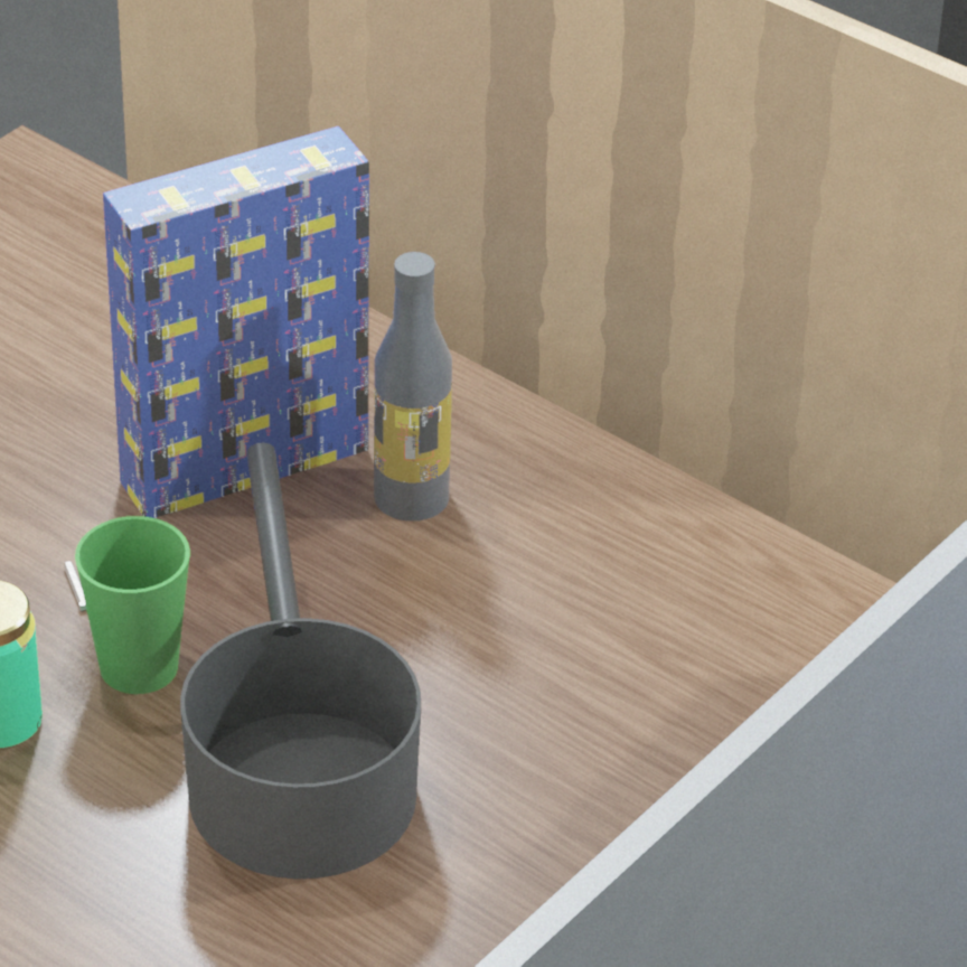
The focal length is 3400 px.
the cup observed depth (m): 2.46
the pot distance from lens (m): 2.5
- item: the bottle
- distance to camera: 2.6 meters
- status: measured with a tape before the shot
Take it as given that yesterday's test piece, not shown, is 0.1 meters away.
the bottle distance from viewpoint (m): 2.6
